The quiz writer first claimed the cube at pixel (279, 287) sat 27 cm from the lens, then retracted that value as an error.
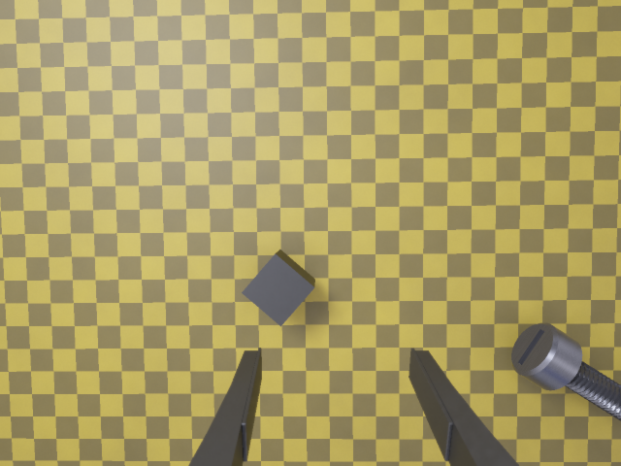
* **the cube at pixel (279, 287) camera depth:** 24 cm
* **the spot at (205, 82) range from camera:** 26 cm
